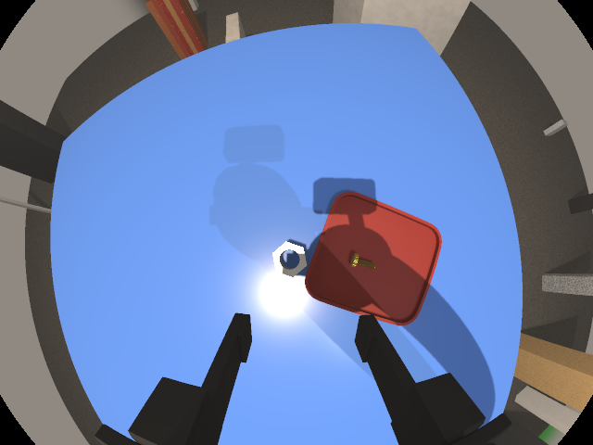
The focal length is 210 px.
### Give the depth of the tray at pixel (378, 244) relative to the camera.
roughly 222 mm

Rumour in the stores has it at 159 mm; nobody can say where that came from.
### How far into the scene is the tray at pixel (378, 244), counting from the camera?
roughly 222 mm

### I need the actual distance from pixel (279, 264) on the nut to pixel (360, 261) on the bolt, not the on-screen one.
roughly 84 mm

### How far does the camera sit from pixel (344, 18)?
roughly 907 mm

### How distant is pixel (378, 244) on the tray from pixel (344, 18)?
roughly 1531 mm

